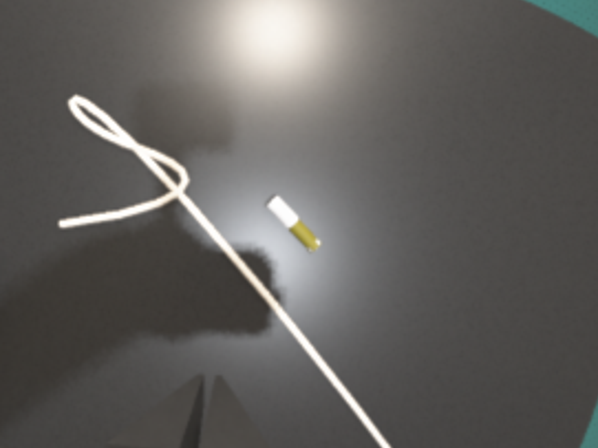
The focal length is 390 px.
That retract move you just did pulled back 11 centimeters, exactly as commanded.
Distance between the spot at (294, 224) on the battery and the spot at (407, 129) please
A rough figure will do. 11 centimeters
